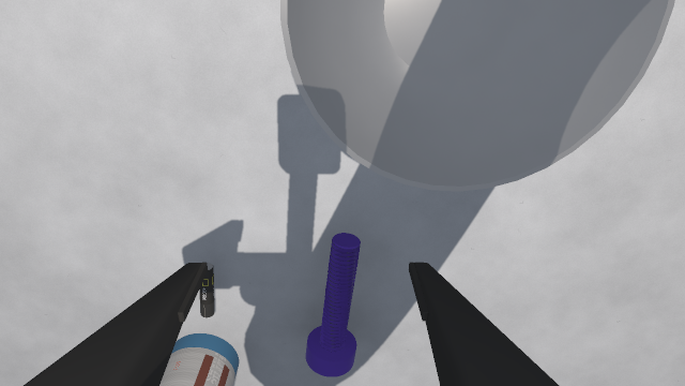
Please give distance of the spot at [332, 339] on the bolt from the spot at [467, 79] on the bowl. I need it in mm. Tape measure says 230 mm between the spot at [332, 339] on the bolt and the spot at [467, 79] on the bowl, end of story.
230 mm

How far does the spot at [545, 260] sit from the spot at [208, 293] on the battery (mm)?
287 mm

